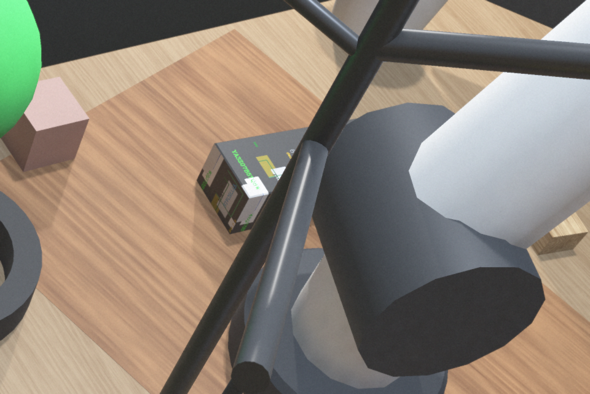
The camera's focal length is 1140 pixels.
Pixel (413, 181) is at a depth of 0.555 meters.
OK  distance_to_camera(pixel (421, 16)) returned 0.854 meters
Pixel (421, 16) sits 0.854 meters from the camera.
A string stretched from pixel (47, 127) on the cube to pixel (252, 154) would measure 0.128 meters.
